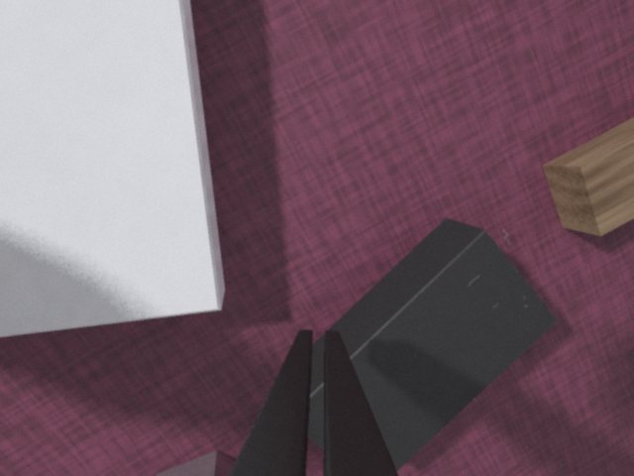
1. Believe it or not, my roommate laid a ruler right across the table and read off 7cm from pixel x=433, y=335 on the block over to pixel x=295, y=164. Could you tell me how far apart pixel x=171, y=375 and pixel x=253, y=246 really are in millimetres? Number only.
54
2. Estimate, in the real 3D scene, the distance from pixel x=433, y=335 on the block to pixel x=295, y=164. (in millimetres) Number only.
70
